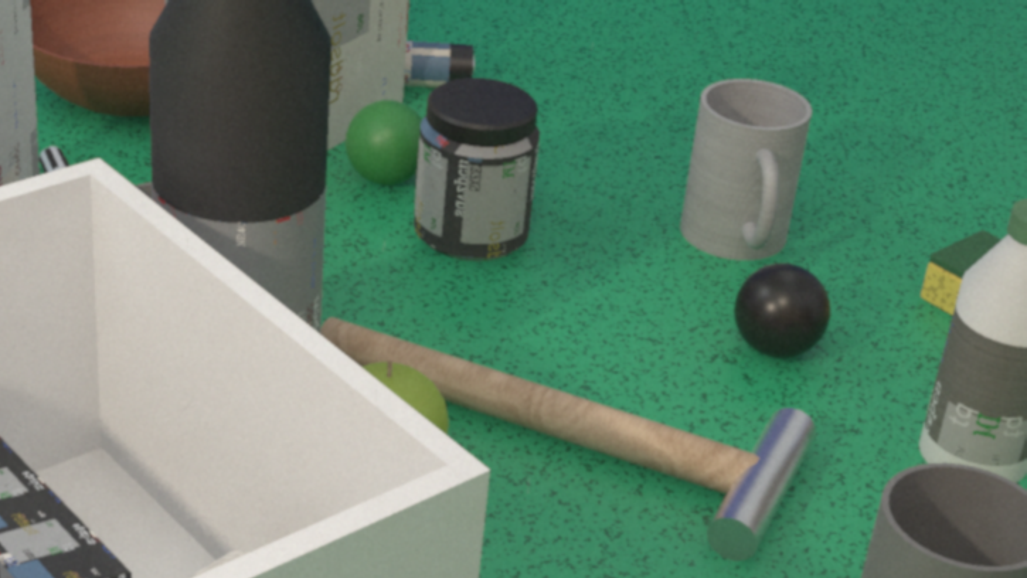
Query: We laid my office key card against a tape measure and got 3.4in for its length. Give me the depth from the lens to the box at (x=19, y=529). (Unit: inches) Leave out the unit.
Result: 31.4
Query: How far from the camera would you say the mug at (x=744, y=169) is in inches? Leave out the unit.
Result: 46.5
